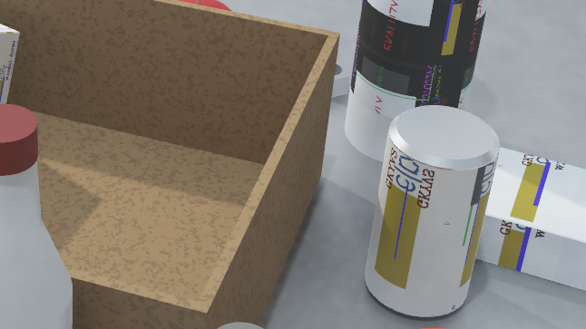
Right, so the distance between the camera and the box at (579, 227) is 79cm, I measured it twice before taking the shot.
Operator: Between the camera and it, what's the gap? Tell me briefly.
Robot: The depth of the box at (579, 227) is 79cm.
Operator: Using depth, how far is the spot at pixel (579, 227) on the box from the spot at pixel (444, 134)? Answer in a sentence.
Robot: Measured point to point, the spot at pixel (579, 227) on the box and the spot at pixel (444, 134) are 13.1cm apart.
